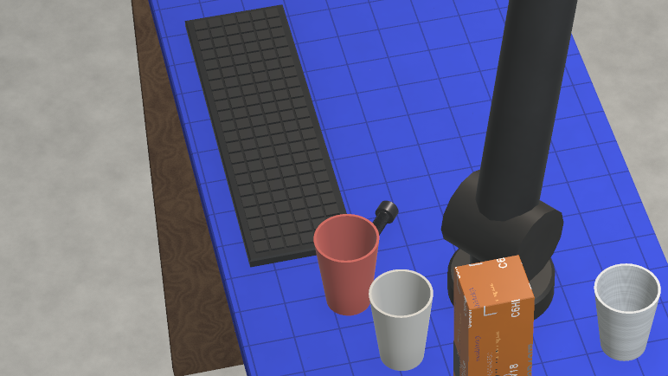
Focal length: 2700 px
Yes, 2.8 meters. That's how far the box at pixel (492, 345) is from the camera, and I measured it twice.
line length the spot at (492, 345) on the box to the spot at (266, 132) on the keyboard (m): 0.5
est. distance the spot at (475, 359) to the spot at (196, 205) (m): 1.1
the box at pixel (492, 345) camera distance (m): 2.8
